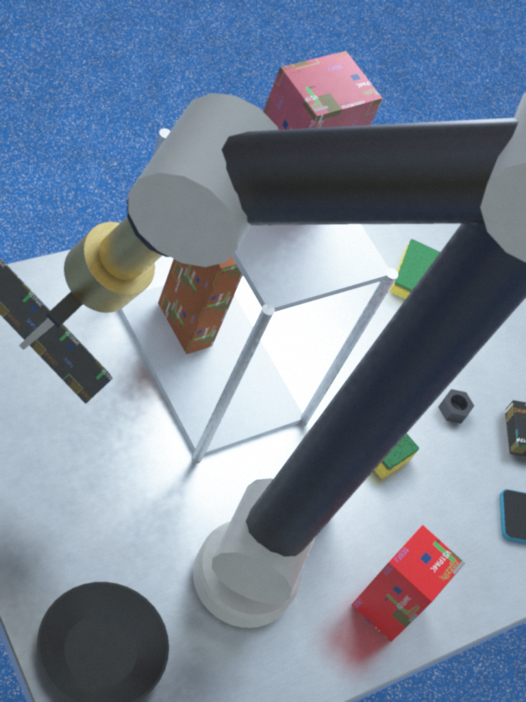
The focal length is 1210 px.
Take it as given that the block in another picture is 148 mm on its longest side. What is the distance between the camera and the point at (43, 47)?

2770 mm

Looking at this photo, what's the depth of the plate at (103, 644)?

1321 mm

